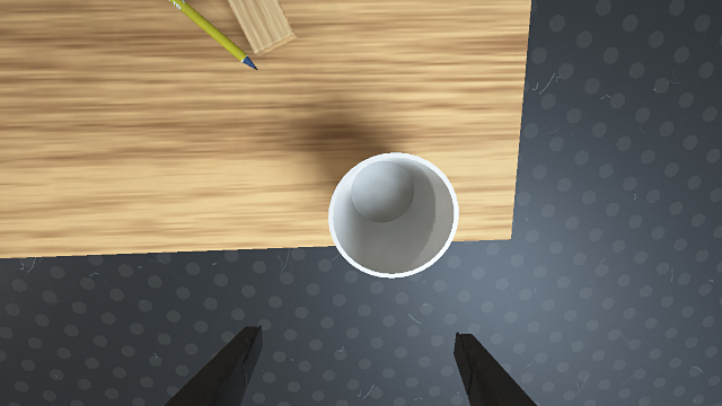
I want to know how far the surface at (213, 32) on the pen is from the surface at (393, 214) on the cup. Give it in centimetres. 20 cm
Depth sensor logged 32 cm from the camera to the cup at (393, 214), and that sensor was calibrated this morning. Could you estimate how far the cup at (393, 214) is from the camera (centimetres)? 32 cm
